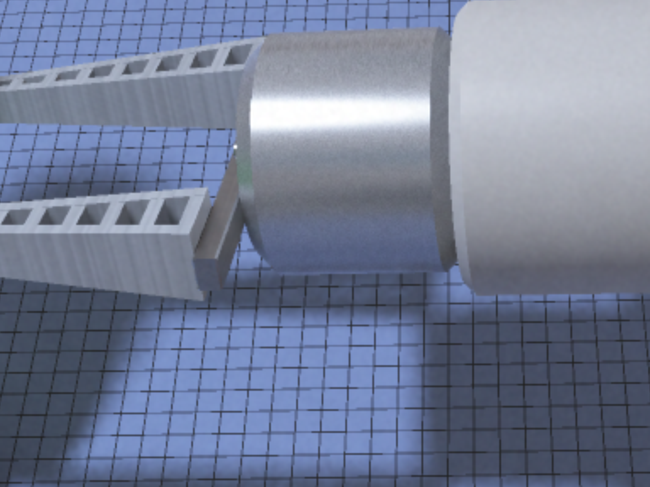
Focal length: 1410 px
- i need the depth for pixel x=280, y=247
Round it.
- 0.34 metres
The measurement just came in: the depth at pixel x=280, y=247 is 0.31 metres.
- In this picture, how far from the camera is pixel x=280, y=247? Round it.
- 0.31 metres
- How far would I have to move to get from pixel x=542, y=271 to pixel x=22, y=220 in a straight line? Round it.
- 0.11 metres
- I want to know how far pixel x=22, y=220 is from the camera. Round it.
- 0.31 metres
